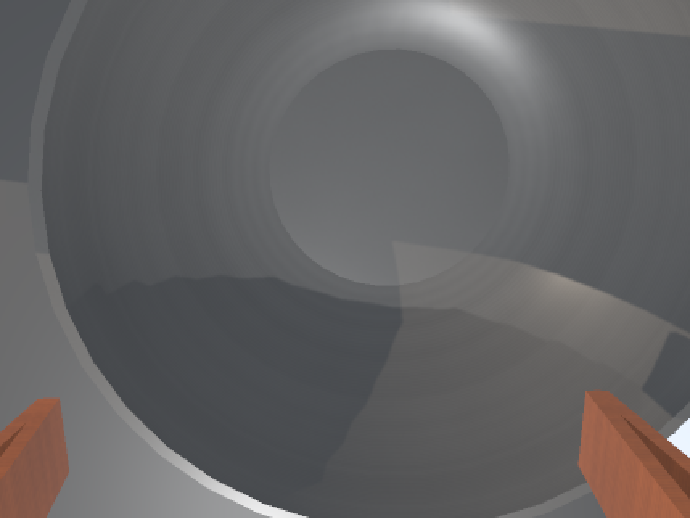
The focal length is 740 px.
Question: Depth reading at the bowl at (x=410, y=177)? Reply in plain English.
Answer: Approximately 0.21 m.

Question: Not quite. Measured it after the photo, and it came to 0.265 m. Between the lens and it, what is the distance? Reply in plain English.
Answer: No need to estimate: it's 0.265 m.

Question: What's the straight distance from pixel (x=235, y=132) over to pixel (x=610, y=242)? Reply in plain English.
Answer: I get 0.132 m.

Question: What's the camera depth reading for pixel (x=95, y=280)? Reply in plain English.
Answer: The depth is 0.223 m.

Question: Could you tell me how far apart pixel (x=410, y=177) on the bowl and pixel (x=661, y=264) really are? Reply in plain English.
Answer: 0.086 m

